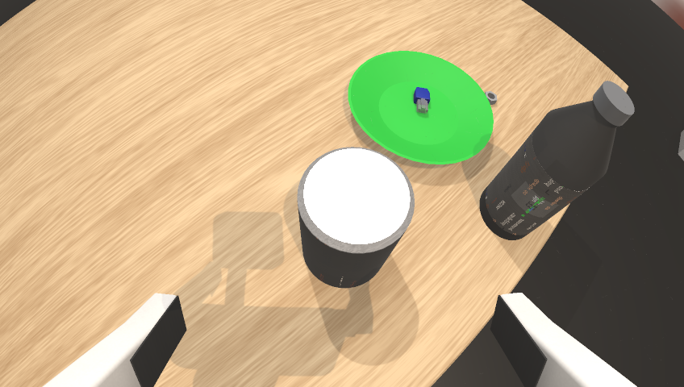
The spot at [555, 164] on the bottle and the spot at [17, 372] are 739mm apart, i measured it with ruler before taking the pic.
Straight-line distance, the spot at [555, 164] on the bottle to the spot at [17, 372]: 739mm.
